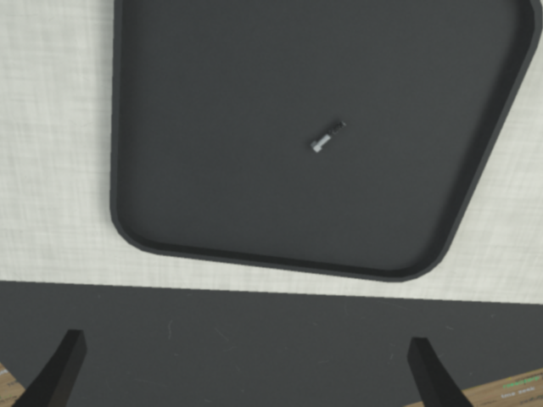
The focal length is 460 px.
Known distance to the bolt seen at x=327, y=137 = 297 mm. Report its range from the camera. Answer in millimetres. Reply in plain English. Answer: The camera sees the bolt seen at x=327, y=137 at a depth of 297 mm.
